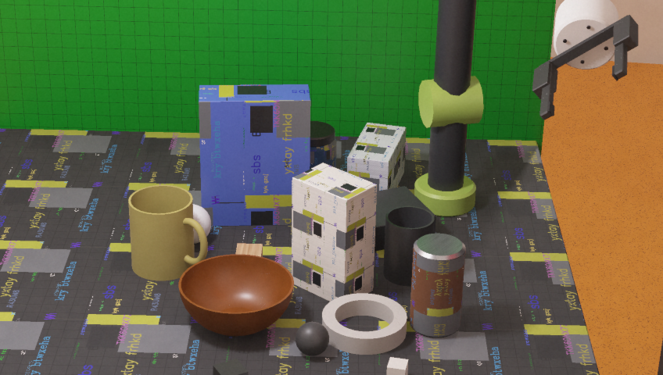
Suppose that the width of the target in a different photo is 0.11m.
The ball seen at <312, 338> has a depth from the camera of 1.75m.
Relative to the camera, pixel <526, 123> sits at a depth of 2.34m.
